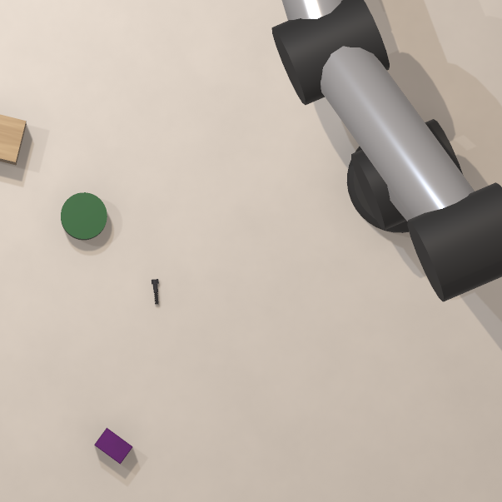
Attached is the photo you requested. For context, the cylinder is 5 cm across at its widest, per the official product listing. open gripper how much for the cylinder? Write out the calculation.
Actual span ≈ 5.0 cm (your figure)
Answer: 5.0 cm
